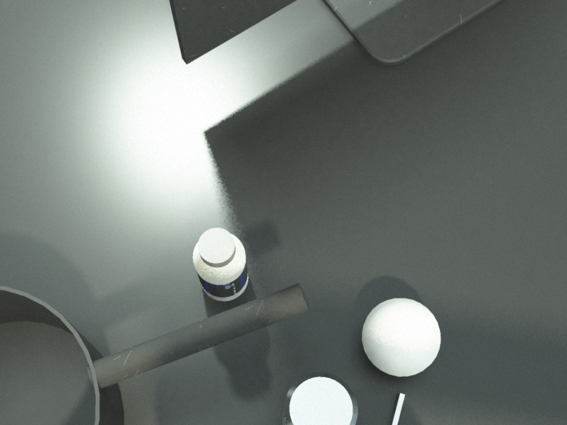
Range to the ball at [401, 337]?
64.9 cm.
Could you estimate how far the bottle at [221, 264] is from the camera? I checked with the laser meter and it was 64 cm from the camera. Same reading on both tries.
64 cm.
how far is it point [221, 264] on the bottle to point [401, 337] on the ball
16 cm.
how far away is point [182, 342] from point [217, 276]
8.5 cm.
